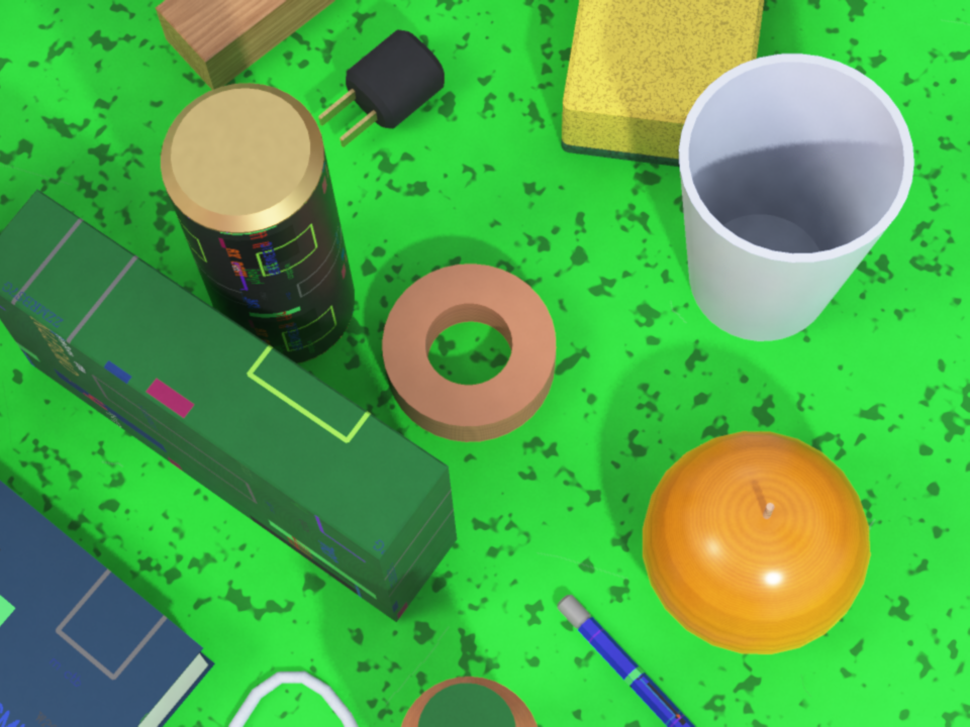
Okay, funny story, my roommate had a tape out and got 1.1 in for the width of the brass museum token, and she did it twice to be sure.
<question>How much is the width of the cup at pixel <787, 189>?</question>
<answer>Around 2.9 in across.</answer>
